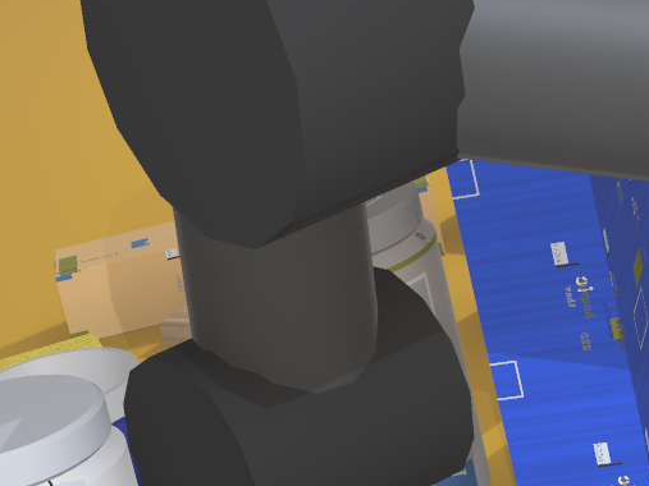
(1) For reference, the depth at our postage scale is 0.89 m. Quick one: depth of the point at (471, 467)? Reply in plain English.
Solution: 1.239 m or so.
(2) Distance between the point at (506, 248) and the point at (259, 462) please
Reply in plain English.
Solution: My estimate is 0.191 m.
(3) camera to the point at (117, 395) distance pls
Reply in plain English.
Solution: The camera is 1.249 m from the point at (117, 395).
